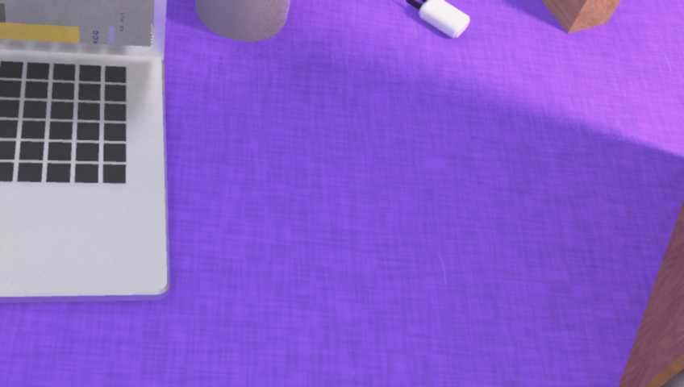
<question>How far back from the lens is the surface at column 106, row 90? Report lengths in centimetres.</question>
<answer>67.7 cm</answer>
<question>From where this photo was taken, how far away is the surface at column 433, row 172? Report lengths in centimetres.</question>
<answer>71.6 cm</answer>
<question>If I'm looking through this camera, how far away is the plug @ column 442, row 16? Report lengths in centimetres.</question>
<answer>80.4 cm</answer>
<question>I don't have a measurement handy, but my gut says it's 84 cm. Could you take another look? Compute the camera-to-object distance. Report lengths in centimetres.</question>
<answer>80.4 cm</answer>
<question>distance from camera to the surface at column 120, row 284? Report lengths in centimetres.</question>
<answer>58.8 cm</answer>
